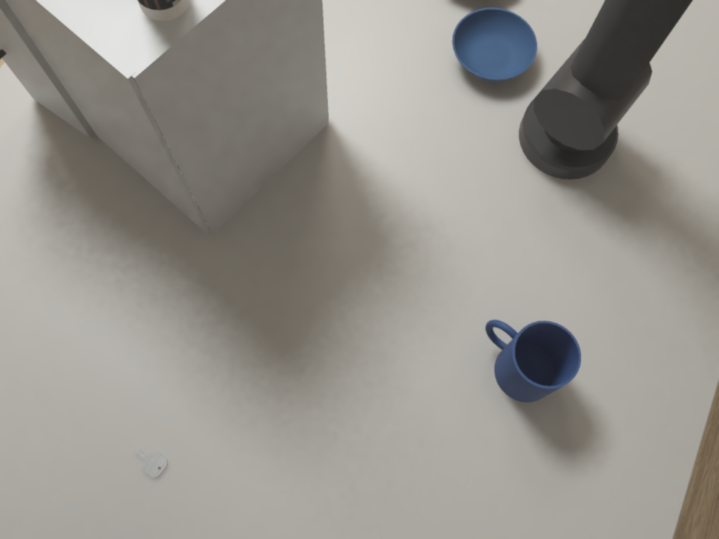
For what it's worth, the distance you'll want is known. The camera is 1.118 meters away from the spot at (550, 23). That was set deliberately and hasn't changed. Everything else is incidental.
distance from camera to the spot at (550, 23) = 1.118 meters.
